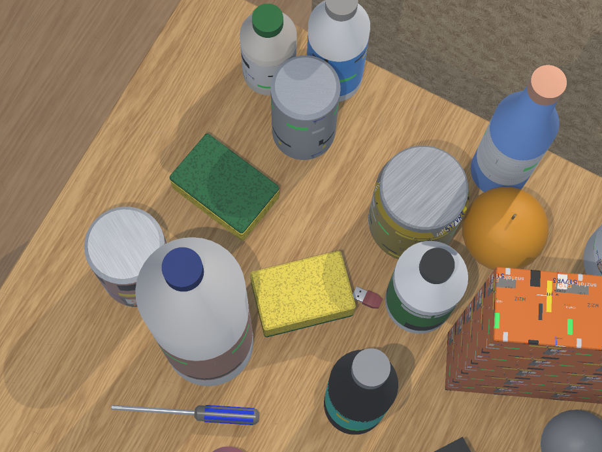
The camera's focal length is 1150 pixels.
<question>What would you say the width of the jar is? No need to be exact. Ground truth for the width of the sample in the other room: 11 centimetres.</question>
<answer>9 centimetres</answer>
